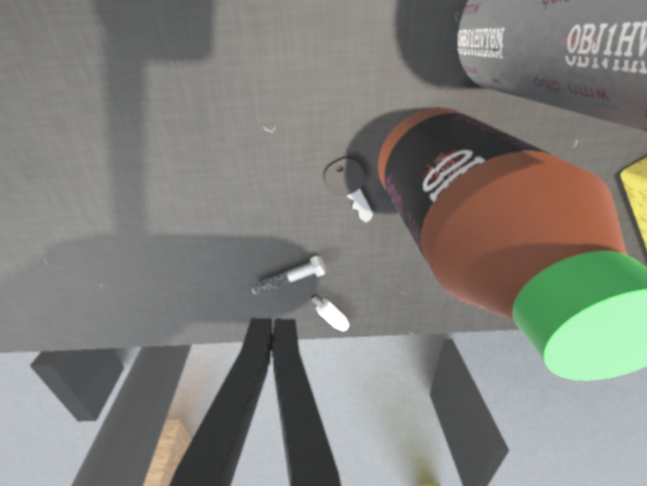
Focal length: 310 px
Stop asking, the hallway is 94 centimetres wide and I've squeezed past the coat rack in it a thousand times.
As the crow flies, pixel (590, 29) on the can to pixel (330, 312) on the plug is 19 centimetres.
